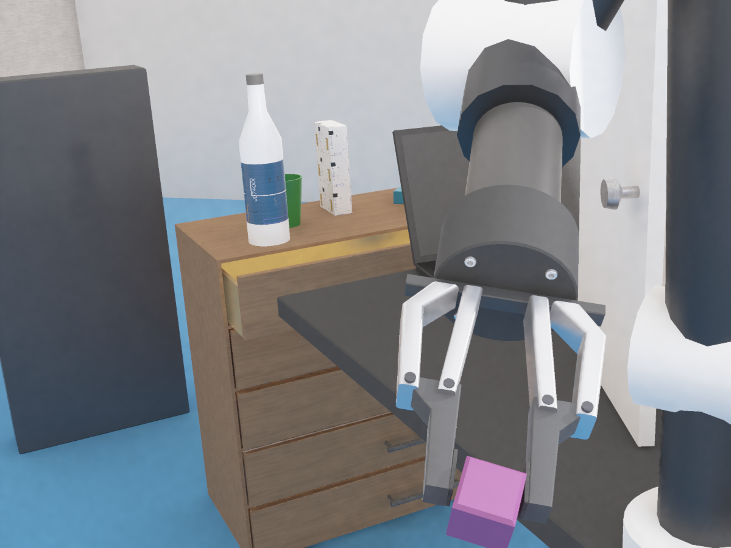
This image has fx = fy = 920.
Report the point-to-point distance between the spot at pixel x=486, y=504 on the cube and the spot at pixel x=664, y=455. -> 34.4 centimeters
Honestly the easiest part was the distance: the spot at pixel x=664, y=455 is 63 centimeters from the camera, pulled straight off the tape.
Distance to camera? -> 63 centimeters
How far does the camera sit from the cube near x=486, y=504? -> 32.2 centimeters
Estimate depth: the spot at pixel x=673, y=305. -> 58.7 centimeters
